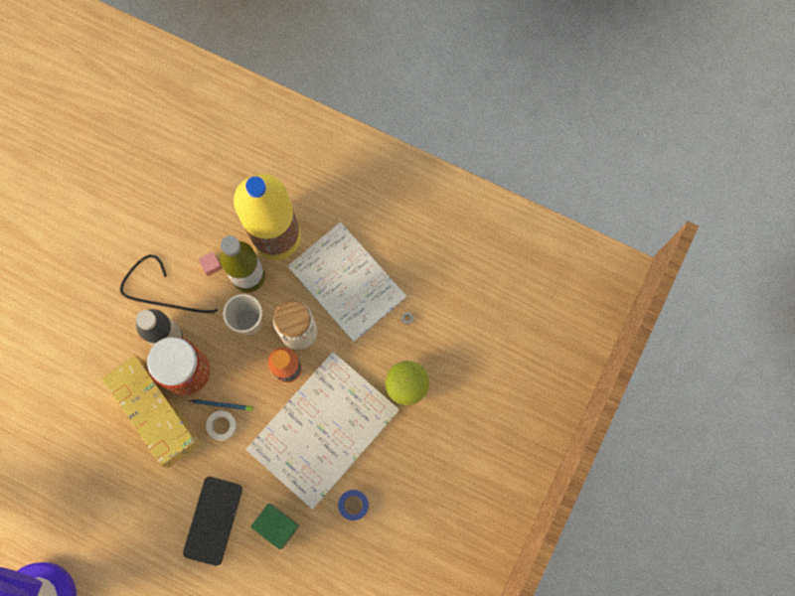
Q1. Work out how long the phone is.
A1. Approximately 0.14 m.

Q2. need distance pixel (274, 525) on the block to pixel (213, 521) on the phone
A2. Approximately 0.12 m.

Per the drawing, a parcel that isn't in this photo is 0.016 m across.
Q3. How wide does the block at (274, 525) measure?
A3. Approximately 0.06 m.

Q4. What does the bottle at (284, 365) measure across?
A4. Approximately 0.05 m.

